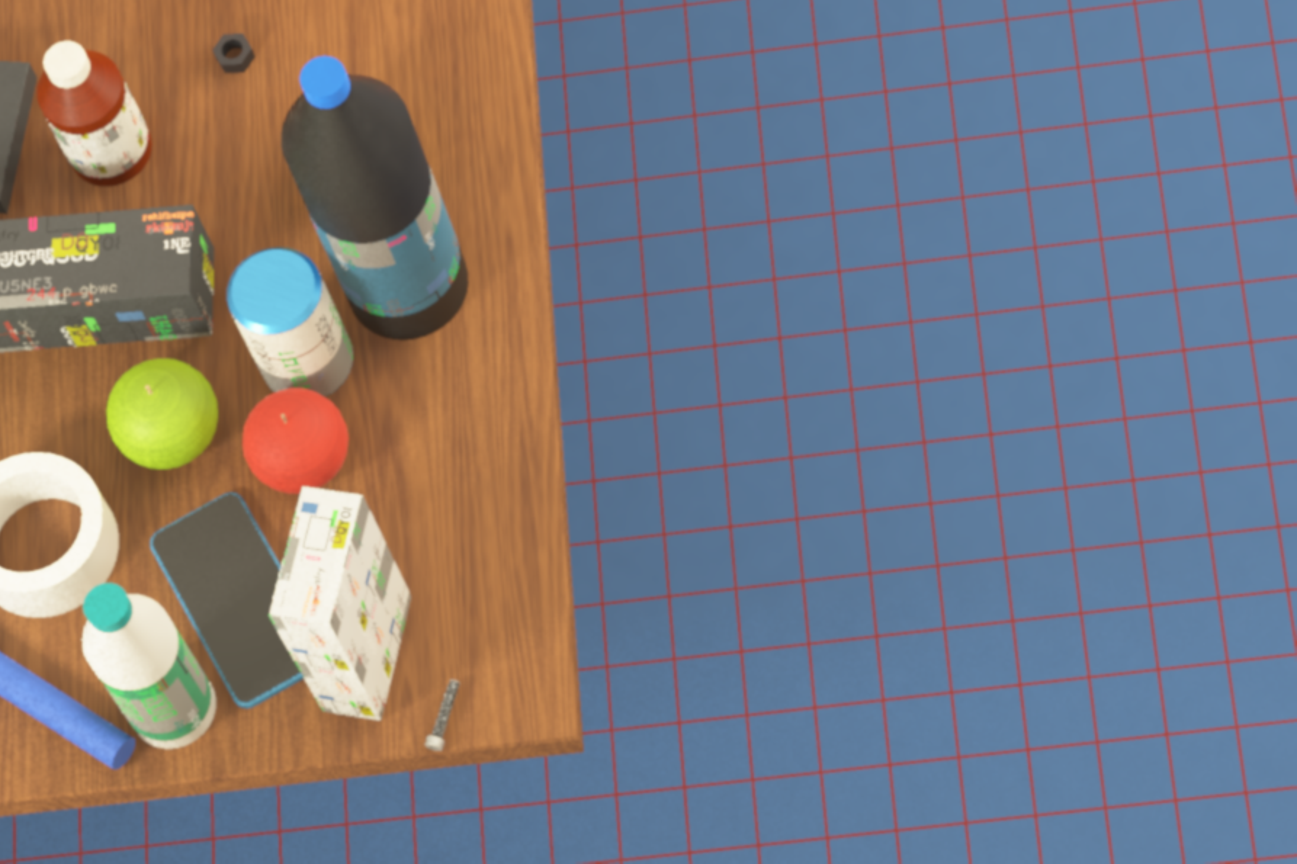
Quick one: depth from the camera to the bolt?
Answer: About 9.5 feet.
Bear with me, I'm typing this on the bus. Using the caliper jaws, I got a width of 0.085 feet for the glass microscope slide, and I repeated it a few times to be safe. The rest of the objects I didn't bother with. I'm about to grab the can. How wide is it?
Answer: I'd say 0.2 feet.
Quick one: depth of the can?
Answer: It's roughly 9.6 feet from the lens.
